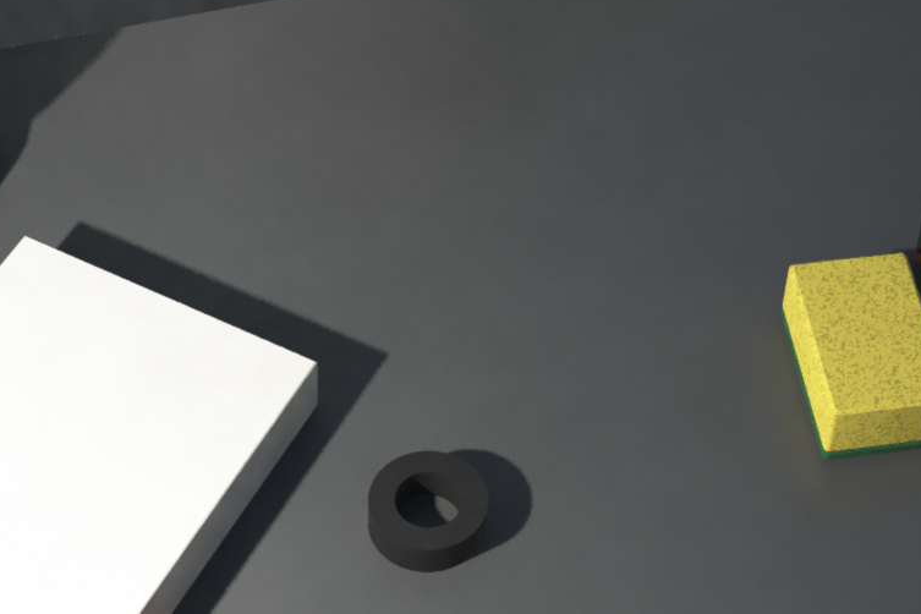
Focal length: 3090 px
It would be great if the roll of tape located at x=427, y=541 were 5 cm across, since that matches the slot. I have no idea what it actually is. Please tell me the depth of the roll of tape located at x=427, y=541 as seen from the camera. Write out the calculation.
Actual span: about 5.6 cm
Endpoints: (368, 511), (487, 511)
Span in the image = 487 - 368 = 119 px
Depth = focal length * actual span / span in the image = 3090 * 5.6 / 119 = 145.4 cm
